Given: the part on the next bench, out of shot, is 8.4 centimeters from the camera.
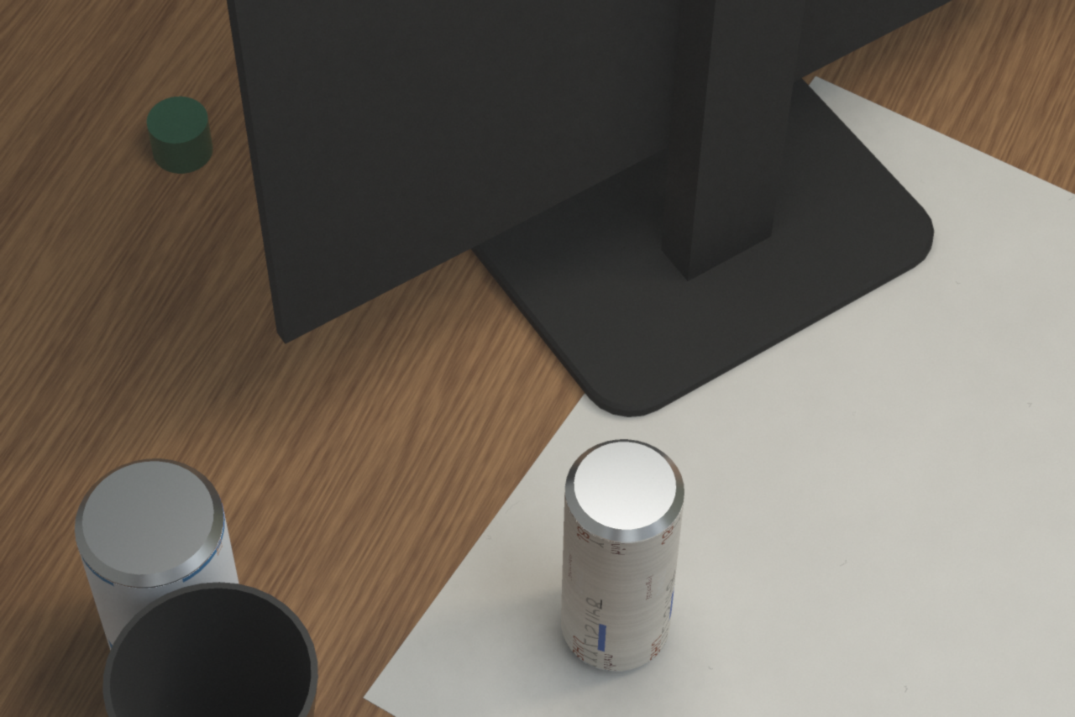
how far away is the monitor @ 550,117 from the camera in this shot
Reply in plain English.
It's roughly 111.8 centimeters from the lens.

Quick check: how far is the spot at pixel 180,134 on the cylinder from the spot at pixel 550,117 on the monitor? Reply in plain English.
Just about 26.6 centimeters.

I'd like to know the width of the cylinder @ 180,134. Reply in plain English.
My estimate is 3.2 centimeters.

